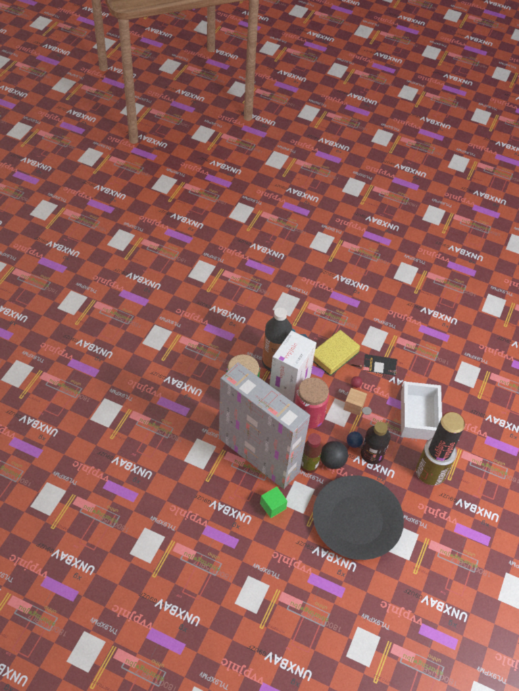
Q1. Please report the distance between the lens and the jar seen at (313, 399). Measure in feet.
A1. roughly 6.6 feet

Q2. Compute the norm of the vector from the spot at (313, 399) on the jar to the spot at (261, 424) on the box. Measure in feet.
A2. roughly 0.6 feet

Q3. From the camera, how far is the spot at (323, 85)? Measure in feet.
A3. roughly 9.5 feet

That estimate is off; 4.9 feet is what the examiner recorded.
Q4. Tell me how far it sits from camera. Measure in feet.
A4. 4.9 feet

